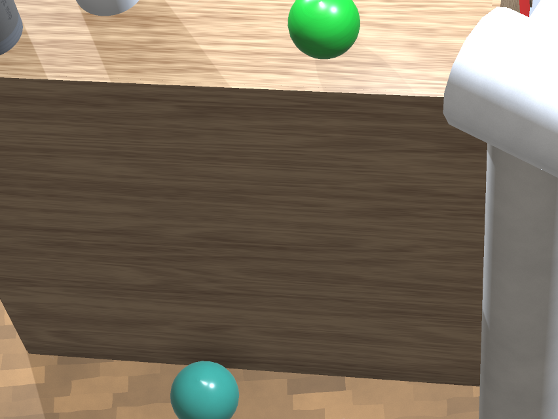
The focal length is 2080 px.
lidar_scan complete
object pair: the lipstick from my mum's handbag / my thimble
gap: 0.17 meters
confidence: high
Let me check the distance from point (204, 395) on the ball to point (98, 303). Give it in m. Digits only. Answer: 0.13
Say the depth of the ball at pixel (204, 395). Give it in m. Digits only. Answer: 1.98
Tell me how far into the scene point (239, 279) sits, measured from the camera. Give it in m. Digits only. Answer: 1.91
